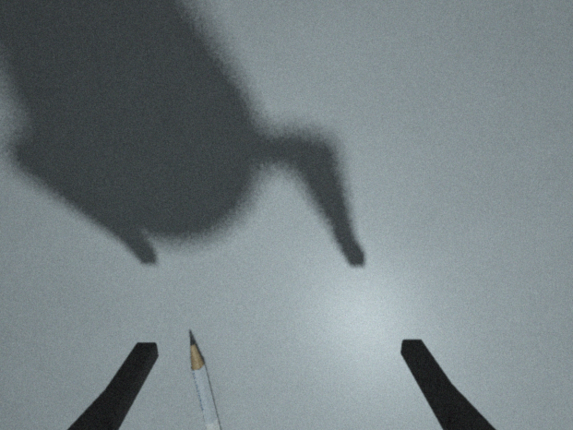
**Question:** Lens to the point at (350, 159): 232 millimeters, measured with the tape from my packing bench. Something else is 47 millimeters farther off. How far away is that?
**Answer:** 279 millimeters

